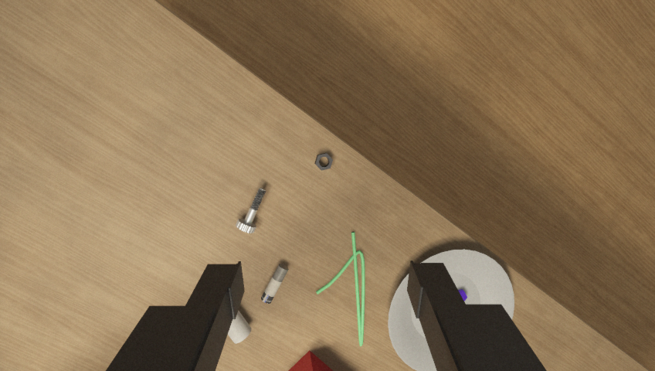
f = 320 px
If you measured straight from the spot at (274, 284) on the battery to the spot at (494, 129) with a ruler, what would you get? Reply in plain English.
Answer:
My estimate is 114.8 centimetres.
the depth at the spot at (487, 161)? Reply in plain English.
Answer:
That's 126.1 centimetres.
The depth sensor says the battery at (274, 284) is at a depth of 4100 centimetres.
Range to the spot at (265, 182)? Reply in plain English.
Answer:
About 40 centimetres.
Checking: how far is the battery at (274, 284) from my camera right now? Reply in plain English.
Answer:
It looks closer to 40.7 centimetres, so I'd double-check that 4100 centimetres.
